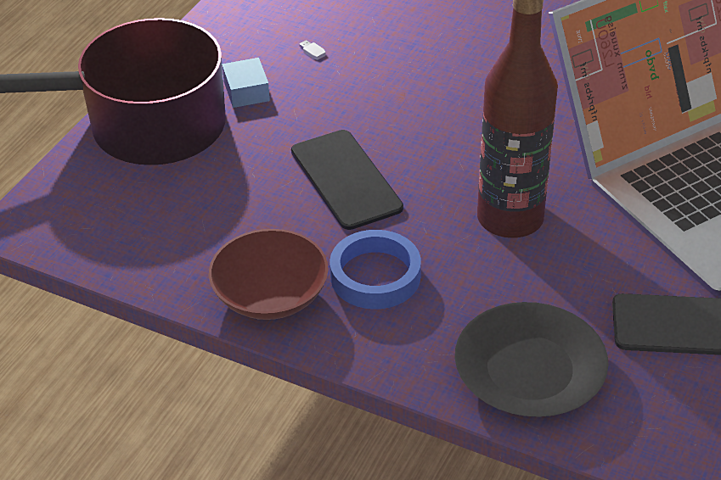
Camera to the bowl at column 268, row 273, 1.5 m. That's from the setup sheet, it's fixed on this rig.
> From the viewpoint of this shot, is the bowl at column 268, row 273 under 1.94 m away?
Yes.
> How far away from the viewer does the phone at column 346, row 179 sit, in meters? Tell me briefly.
1.6 m.
